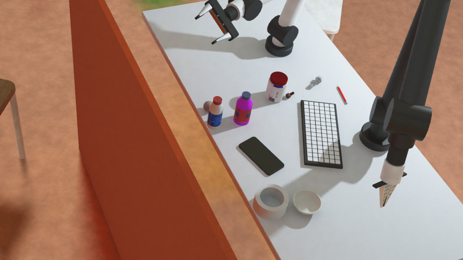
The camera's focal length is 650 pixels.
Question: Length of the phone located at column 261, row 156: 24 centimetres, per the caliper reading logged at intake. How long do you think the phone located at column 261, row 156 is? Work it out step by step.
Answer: Real size ≈ 24.0 cm, as given
So the length is 24.0 cm.
